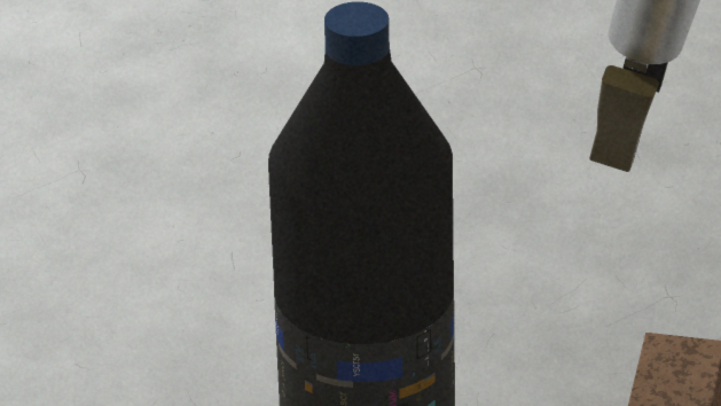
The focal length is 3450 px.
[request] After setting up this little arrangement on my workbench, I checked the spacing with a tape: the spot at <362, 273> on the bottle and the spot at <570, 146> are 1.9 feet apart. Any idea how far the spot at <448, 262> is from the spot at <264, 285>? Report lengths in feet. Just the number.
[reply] 1.3
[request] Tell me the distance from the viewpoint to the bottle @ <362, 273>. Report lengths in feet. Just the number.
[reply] 6.8
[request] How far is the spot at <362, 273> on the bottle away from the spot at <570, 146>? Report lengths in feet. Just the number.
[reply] 1.9
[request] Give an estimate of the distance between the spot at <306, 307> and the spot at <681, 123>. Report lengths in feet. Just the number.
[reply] 2
